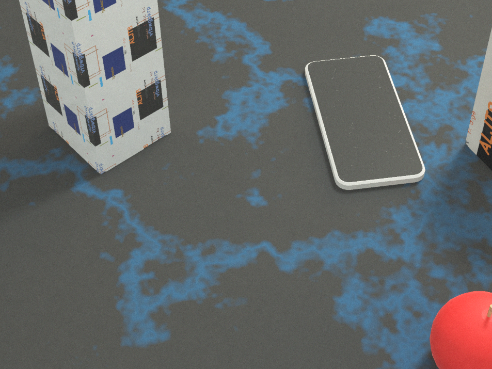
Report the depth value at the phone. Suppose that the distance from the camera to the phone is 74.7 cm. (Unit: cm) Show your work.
Depth = 74.7 cm, as given
So the depth is 74.7 cm.
